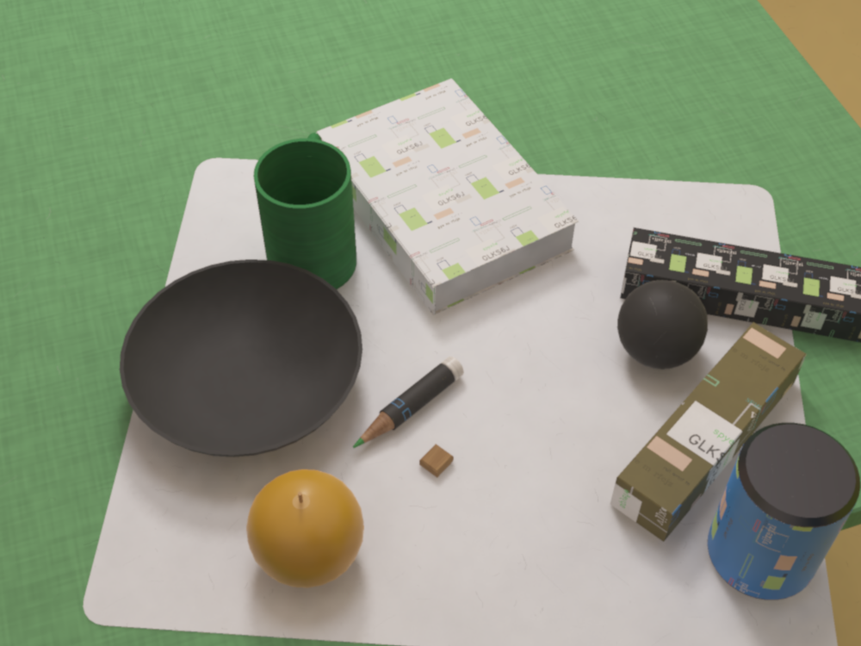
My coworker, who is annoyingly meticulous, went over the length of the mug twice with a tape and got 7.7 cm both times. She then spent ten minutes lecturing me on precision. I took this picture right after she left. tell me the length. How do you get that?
Actual size = 7.7 cm (given)
So the length is 7.7 cm.
